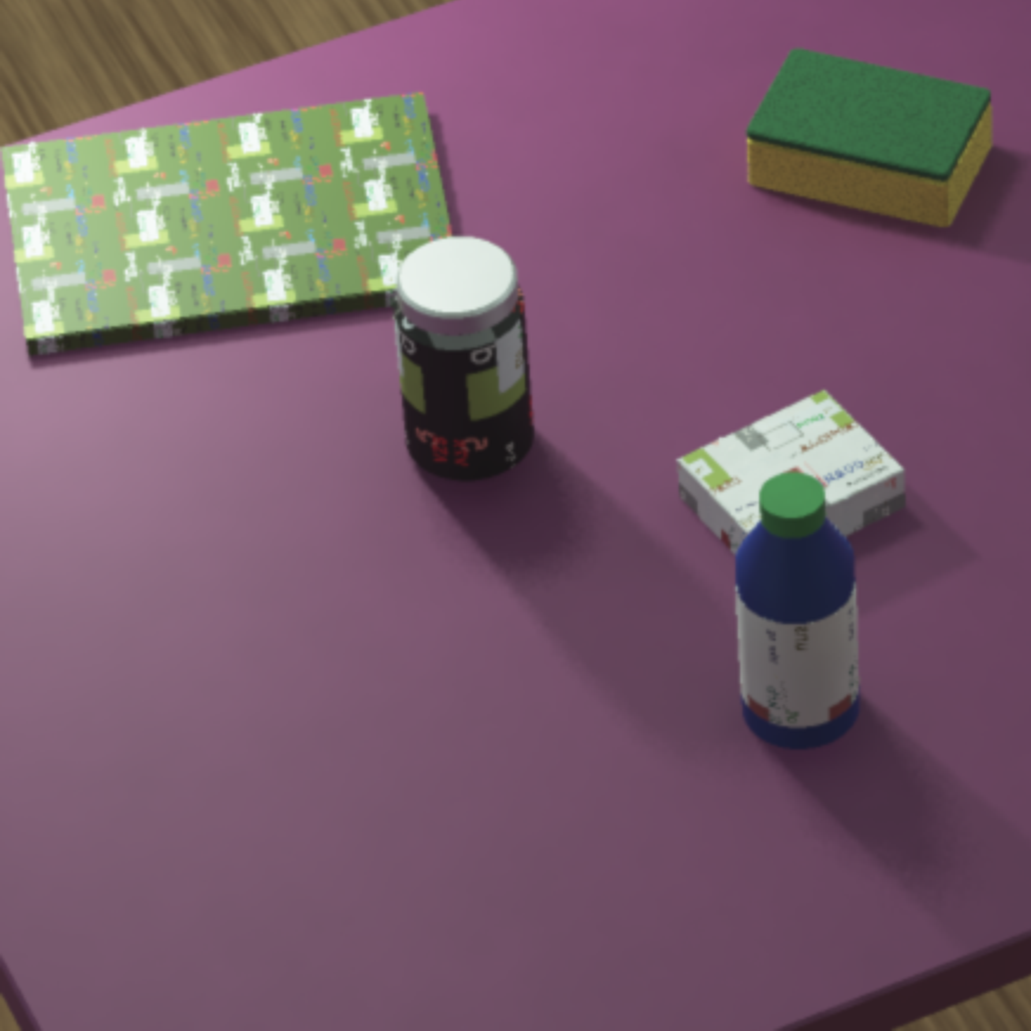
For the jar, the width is 0.06 m.
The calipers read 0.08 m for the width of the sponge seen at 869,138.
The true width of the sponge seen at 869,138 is 0.08 m.
